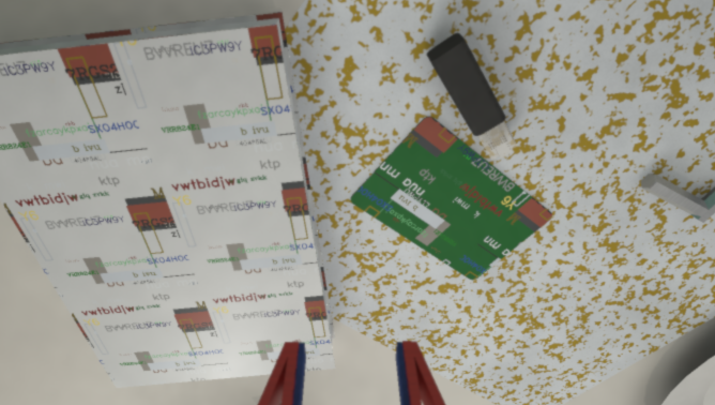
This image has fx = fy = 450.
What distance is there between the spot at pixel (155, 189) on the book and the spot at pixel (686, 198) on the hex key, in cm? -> 23.5
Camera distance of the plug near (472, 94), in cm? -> 17.4
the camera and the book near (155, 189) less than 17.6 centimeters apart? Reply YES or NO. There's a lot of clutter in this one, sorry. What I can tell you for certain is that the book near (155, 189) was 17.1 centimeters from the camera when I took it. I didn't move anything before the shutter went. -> YES
